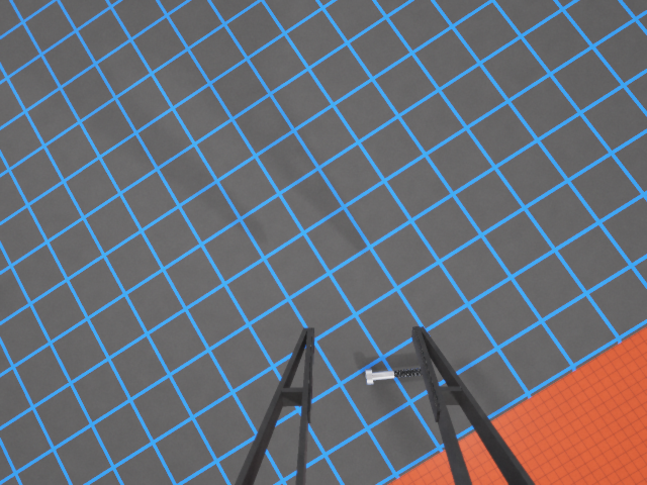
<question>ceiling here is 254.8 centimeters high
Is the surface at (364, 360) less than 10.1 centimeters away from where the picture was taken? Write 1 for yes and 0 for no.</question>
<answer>0</answer>
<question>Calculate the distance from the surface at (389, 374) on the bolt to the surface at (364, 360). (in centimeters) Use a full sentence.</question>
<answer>Taking depth into account, the surface at (389, 374) on the bolt and the surface at (364, 360) are 1.1 centimeters apart.</answer>
